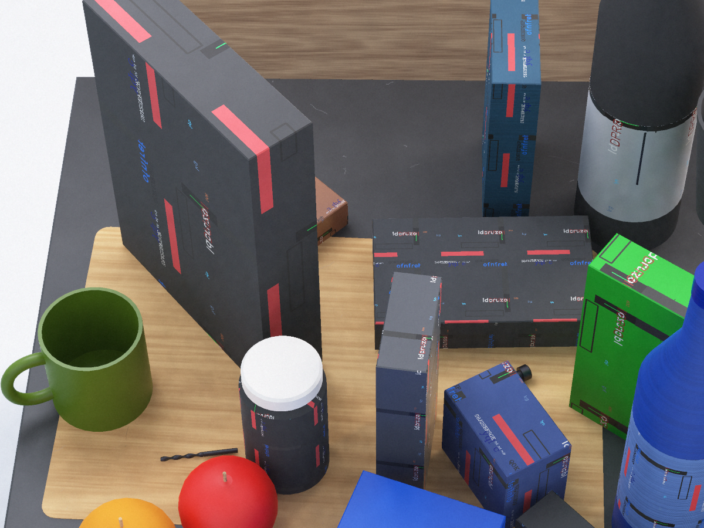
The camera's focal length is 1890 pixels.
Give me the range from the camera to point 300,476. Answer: 141 cm
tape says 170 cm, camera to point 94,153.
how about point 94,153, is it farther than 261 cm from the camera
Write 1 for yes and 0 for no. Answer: 0
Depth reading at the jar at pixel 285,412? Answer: 138 cm
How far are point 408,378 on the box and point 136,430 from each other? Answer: 28 cm
